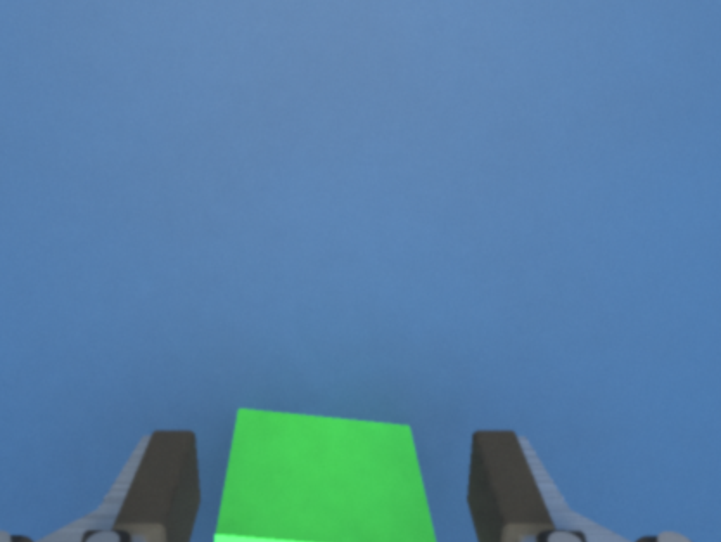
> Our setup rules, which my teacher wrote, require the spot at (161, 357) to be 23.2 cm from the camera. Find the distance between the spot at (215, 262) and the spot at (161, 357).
~3.1 cm
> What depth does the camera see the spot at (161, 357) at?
The depth is 17.8 cm.
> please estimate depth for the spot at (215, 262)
Roughly 16.9 cm from the viewpoint.
